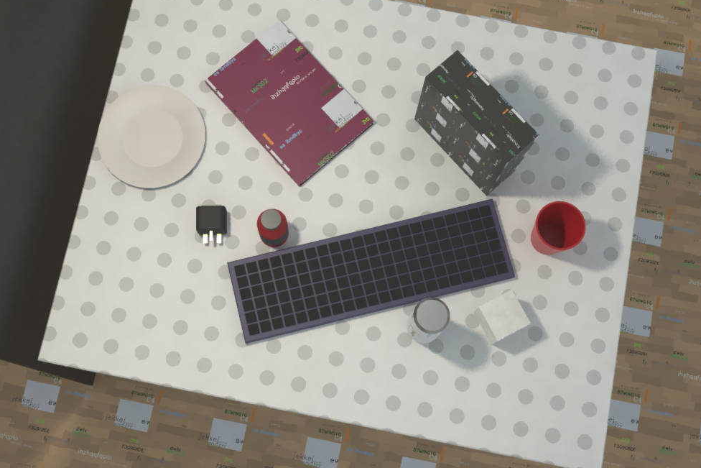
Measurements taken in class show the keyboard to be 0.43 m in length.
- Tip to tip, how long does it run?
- 0.43 m
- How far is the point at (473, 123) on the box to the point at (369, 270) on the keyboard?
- 0.29 m
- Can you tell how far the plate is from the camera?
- 1.66 m
